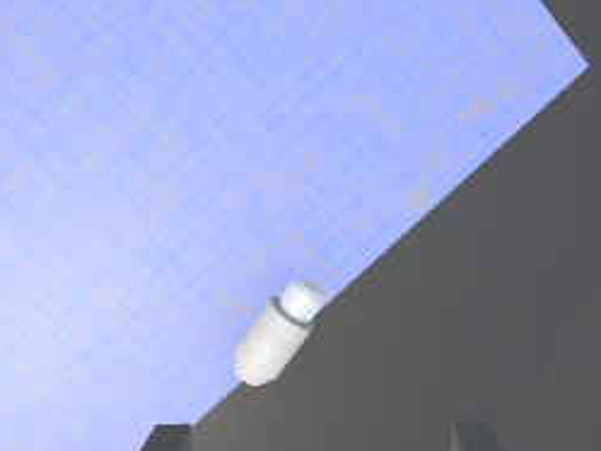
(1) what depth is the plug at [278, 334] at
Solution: 0.224 metres
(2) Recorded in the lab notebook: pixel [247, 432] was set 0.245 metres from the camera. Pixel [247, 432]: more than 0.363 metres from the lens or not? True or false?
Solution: False
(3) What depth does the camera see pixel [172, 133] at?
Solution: 0.215 metres
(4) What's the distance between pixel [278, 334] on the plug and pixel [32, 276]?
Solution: 0.1 metres
